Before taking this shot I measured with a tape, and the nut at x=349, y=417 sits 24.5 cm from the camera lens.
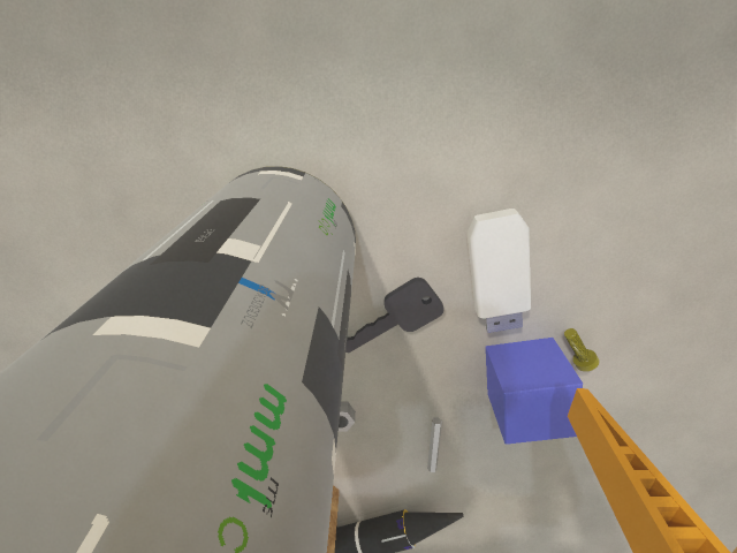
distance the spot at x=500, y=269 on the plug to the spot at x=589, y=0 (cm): 11.1
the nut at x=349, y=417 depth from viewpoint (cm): 24.5
